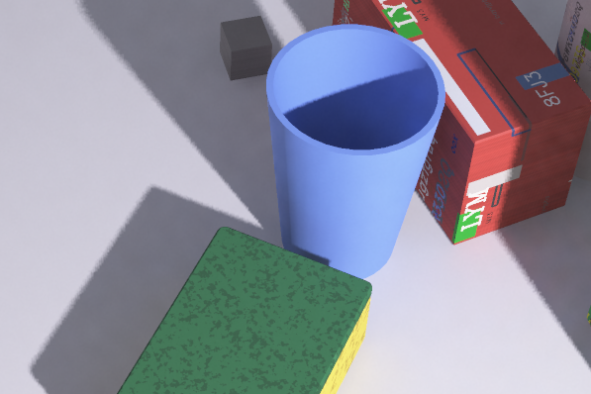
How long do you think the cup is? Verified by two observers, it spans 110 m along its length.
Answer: About 109 millimetres, going by the photo. Is 110 m a typo?
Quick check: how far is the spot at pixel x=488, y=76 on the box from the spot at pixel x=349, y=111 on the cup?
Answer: About 64 millimetres.
